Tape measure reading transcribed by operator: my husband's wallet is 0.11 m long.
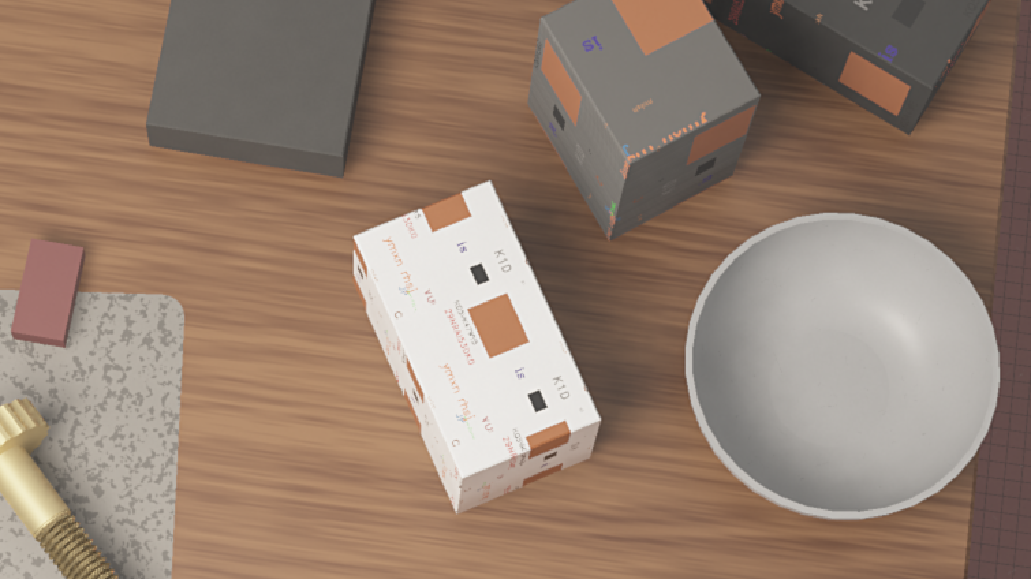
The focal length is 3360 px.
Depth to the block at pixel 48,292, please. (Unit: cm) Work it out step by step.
Physical span: about 4.6 cm
Opposite edges: (37, 342), (58, 243)
Span in pixels = sqrt((58 - 37)^2 + (342 - 243)^2) = 101 px
Depth = focal length * physical span / span in pixels = 3360 * 4.6 / 101 = 153.0 cm
